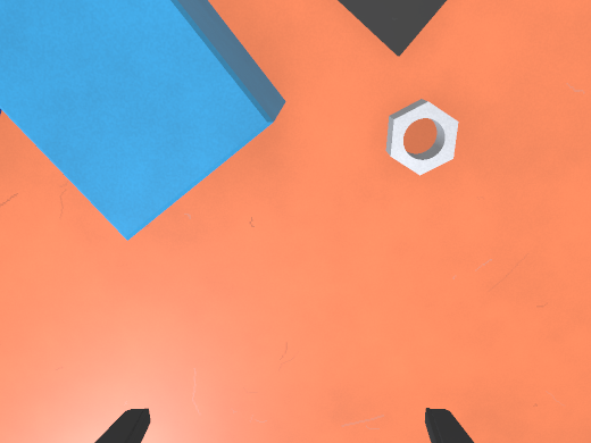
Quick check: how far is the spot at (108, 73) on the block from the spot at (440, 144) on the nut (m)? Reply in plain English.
Going straight from the spot at (108, 73) on the block to the spot at (440, 144) on the nut covers 0.129 m.

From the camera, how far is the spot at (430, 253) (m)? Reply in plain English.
Measured from the camera, the spot at (430, 253) is 0.227 m away.

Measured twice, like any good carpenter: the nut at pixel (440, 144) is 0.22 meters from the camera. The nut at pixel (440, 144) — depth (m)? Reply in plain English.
The distance from the camera to the nut at pixel (440, 144) is 0.22 m.

